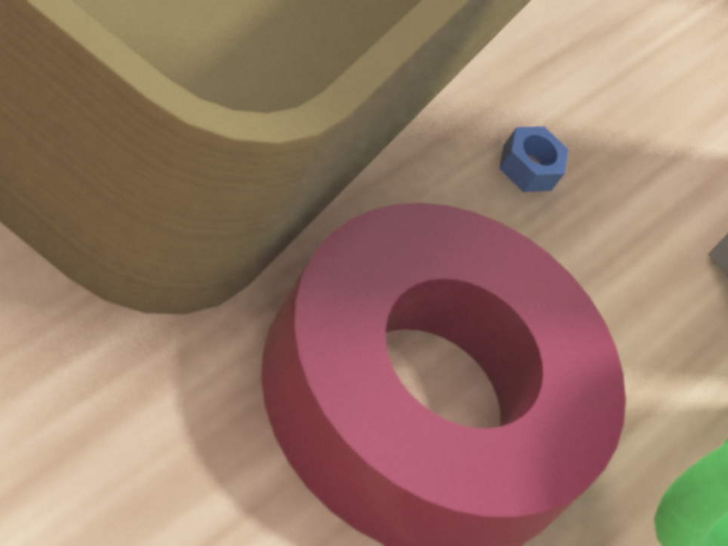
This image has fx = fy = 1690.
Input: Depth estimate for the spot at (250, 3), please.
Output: about 36.4 cm
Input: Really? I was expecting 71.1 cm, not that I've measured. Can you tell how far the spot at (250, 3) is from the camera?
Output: about 36.4 cm
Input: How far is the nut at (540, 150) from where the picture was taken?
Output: about 37.3 cm
